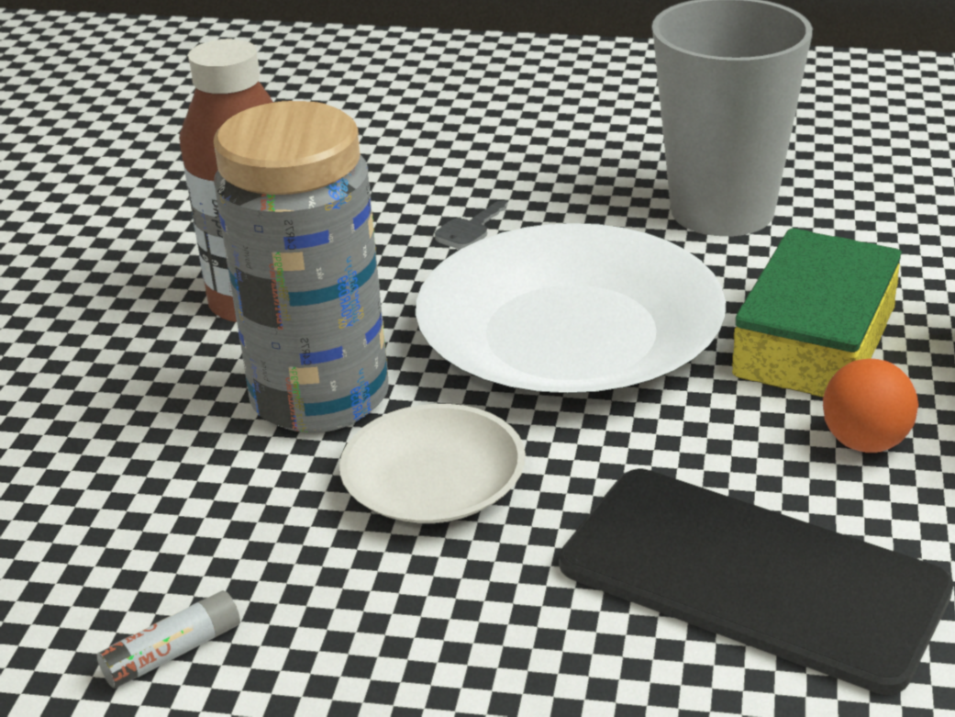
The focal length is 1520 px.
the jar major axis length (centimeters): 14.1
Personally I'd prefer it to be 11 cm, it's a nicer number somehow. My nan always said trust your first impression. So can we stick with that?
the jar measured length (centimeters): 14.1
